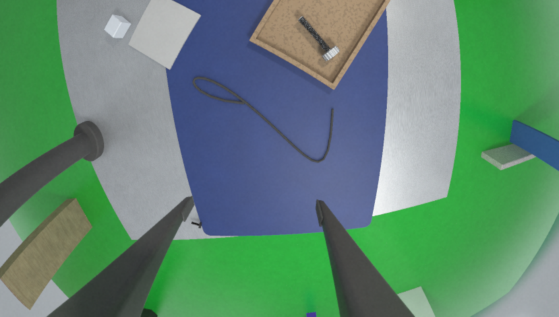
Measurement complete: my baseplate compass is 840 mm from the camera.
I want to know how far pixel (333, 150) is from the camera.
Around 391 mm
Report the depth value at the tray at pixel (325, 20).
Around 299 mm
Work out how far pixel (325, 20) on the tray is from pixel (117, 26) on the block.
Around 350 mm
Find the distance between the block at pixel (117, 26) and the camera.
Around 266 mm
